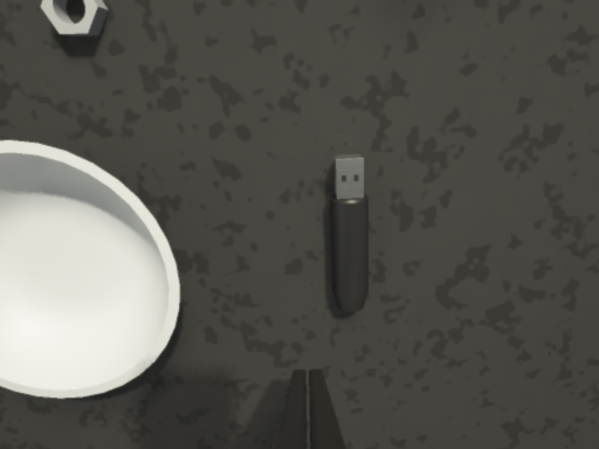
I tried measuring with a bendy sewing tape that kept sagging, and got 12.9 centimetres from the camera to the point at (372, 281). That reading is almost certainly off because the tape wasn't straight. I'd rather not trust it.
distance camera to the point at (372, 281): 14.4 centimetres.
